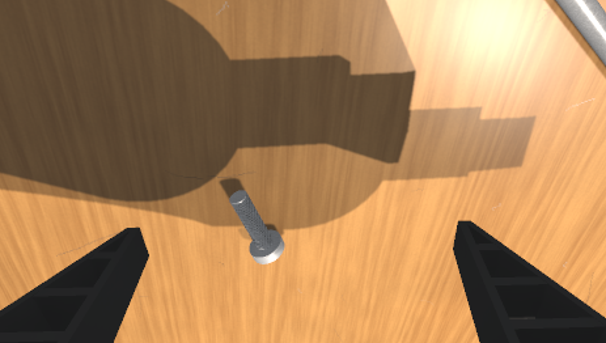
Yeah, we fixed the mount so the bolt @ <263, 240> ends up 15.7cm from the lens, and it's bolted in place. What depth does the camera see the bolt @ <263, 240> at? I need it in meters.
0.157 m.
